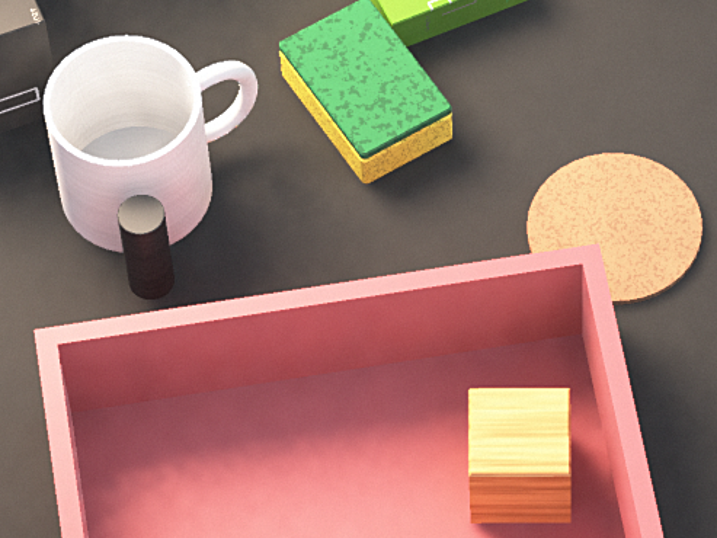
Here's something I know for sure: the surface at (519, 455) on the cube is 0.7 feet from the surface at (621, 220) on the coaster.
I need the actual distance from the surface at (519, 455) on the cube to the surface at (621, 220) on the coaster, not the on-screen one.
0.7 feet
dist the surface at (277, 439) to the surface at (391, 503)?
0.3 feet
